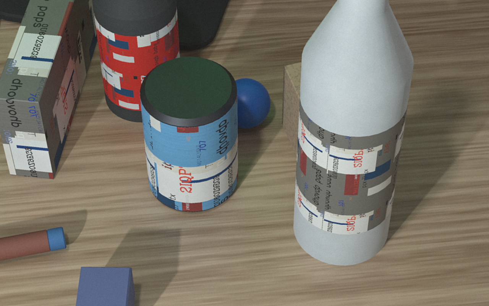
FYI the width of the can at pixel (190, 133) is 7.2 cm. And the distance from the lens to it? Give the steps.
Physical span ≈ 7.2 cm (given)
Edge pixels: (144, 135), (237, 133)
Span in pixels = √((237 - 144)² + (135 - 133)²) = 93 px
Focal length ≈ 1150 px
Depth = focal length · physical span / span in pixels = 1150 · 7.2 / 93 = 89.0 cm
